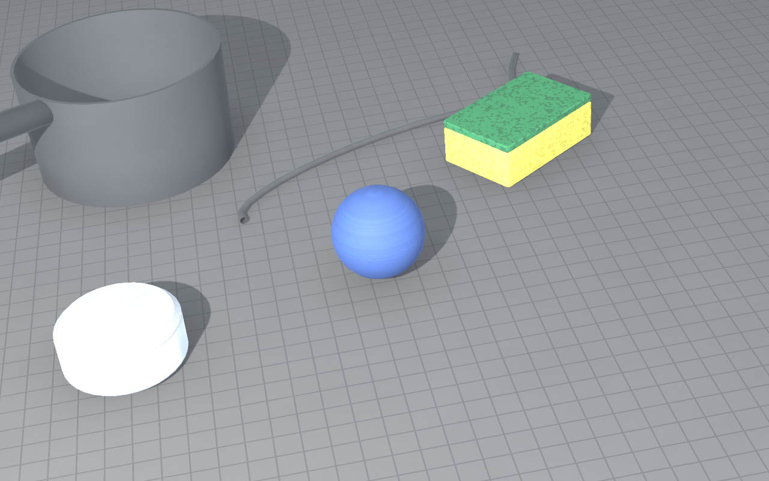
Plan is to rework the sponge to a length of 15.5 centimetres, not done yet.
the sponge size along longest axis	11.9 centimetres
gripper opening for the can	8.3 centimetres
